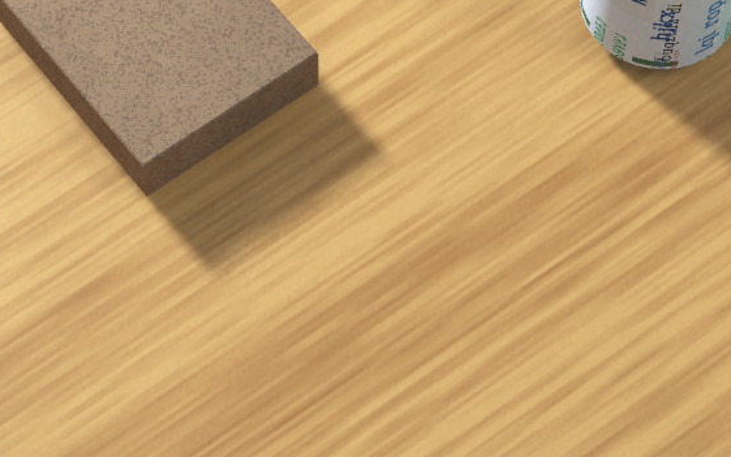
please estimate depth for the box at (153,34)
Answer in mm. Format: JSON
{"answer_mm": 1188}

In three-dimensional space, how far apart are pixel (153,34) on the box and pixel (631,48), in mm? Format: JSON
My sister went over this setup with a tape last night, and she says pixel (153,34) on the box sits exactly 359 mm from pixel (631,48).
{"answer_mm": 359}

